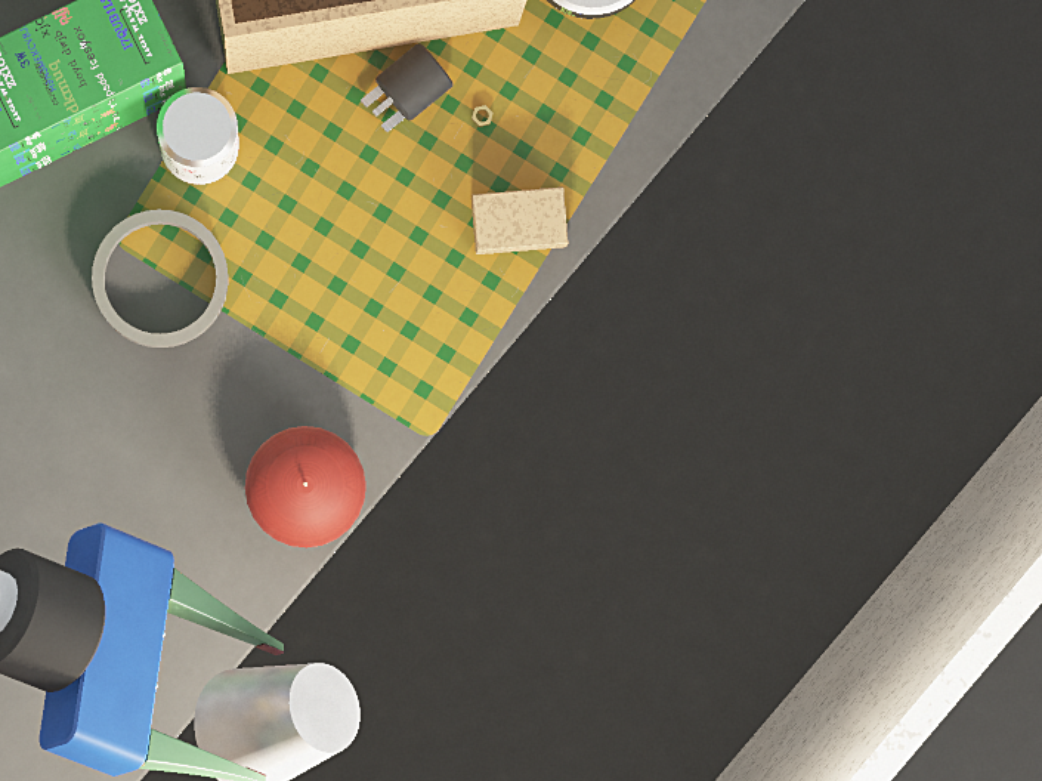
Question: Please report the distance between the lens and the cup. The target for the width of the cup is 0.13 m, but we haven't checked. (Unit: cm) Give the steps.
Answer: True span ≈ 9.6 cm
Edge pixels: (209, 751), (343, 676)
Span in the image = √((343 − 209)² + (751 − 676)²) = 154 px
Focal length ≈ 6210 px
Distance from the camera = focal length × true span / span in the image = 6210 × 9.6 / 154 = 387.1 cm
